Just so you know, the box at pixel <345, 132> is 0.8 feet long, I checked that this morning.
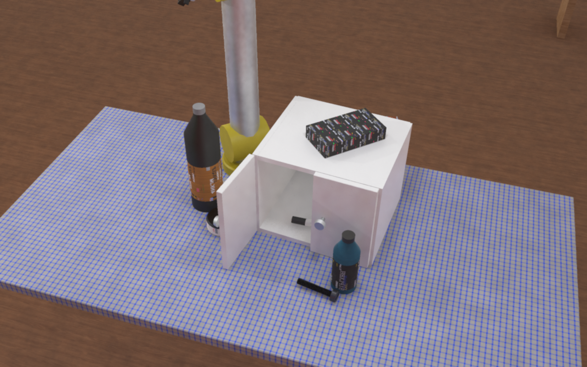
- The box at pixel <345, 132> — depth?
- 6.8 feet
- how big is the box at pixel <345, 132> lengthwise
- 0.8 feet
